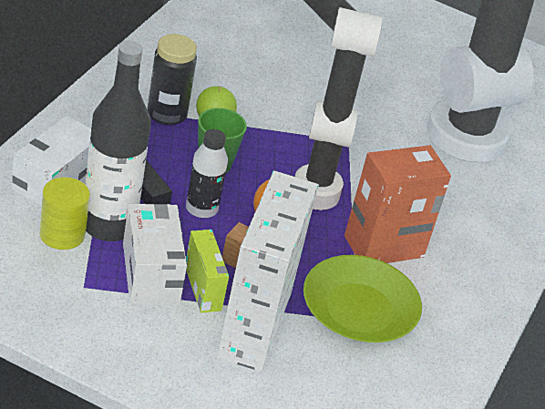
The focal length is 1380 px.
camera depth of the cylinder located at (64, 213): 6 ft
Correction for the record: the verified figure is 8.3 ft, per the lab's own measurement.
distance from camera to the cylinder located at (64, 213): 8.3 ft
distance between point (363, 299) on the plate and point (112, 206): 1.6 ft
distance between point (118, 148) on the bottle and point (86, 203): 0.4 ft
